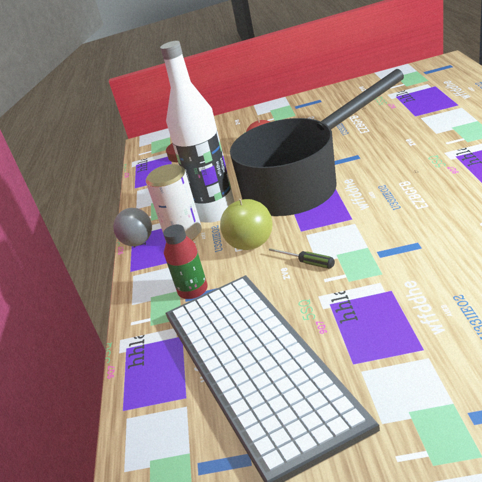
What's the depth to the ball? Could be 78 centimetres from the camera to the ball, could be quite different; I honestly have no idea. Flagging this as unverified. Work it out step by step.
True size ≈ 6.4 cm
Opposite edges: (113, 227), (151, 227)
Size in the image = 151 - 113 = 38 px
Focal length ≈ 570 px
Distance from the camera = focal length * true size / size in the image = 570 * 6.4 / 38 = 96.0 cm
